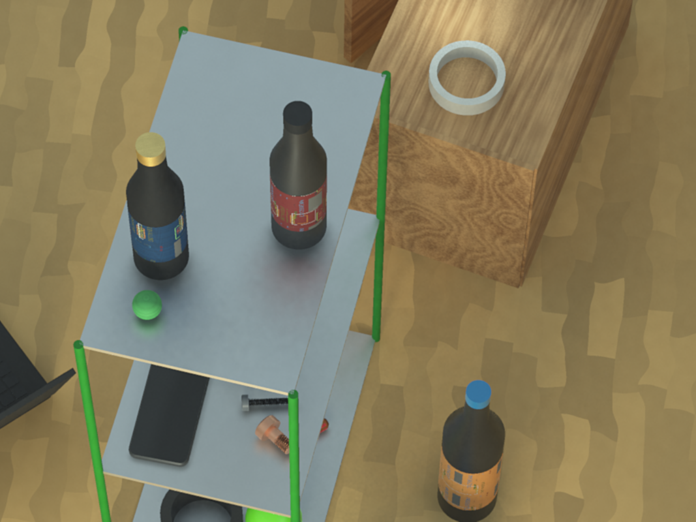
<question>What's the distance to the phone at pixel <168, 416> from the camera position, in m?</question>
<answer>approx. 3.37 metres</answer>
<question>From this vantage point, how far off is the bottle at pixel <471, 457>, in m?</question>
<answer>approx. 3.5 metres</answer>
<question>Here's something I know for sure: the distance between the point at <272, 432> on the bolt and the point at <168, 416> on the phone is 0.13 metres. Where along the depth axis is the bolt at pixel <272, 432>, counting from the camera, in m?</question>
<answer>approx. 3.46 metres</answer>
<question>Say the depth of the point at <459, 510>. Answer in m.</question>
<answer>approx. 3.77 metres</answer>
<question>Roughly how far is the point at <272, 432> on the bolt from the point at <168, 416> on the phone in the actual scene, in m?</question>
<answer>0.13 metres</answer>
